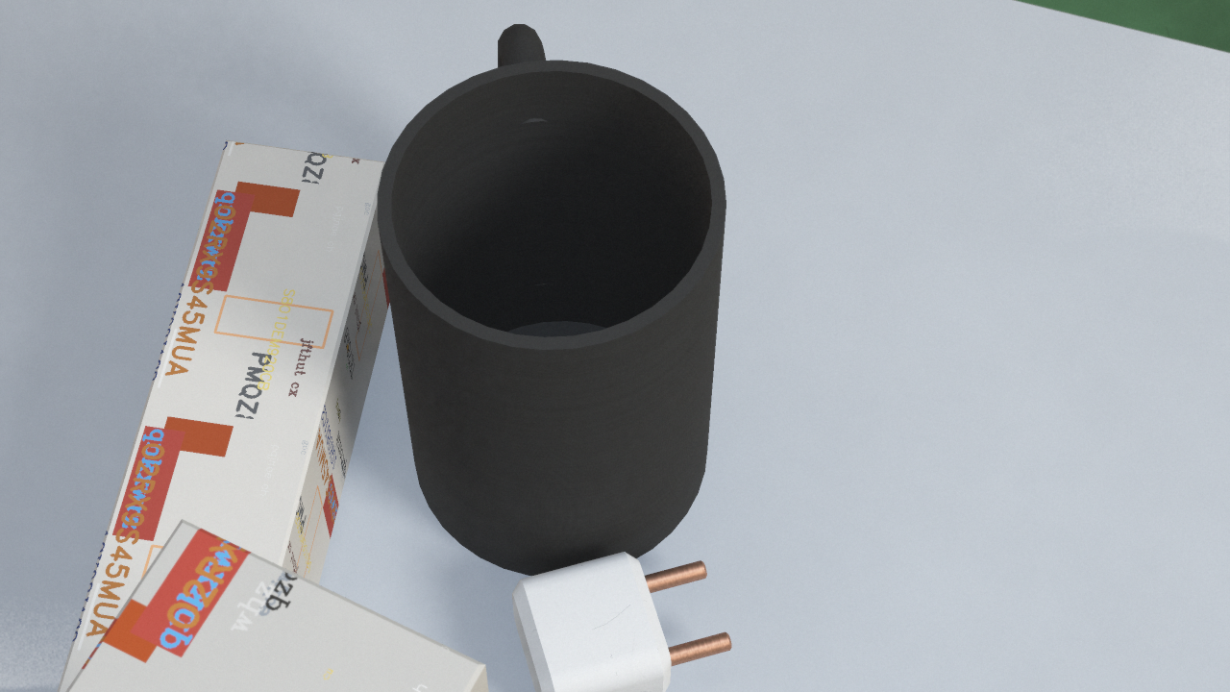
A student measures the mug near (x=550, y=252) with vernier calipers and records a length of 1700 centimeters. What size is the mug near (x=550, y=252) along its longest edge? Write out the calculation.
1700 centimeters can't be right, so I'll go by the picture.
Distance from the camera: about 53.9 cm
Opposite edges: (523, 24), (605, 555)
Span in pixels = sqrt((605 - 523)^2 + (555 - 24)^2) = 537 px
Focal length: about 2330 px
Actual span = distance from the camera * span in pixels / focal length = 53.9 * 537 / 2330 = 12.4 cm
